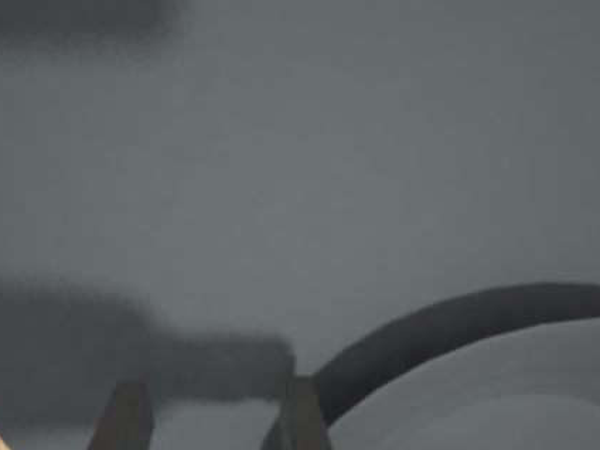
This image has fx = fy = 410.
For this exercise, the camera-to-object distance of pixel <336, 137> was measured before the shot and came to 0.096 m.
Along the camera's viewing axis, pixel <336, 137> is 0.096 m out.
